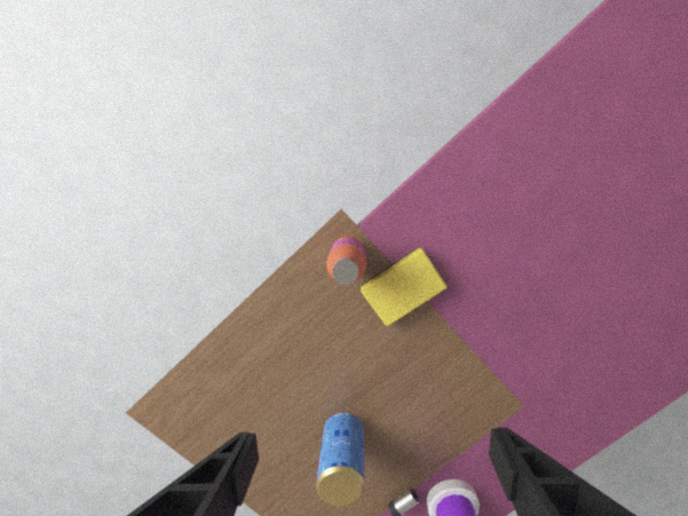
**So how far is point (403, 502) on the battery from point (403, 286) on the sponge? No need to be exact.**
Approximately 39 cm

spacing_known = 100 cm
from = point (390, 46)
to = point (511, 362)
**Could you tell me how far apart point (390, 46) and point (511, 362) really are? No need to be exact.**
100 cm

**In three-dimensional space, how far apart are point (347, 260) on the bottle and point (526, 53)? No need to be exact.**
Approximately 110 cm

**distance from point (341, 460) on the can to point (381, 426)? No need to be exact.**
Approximately 12 cm

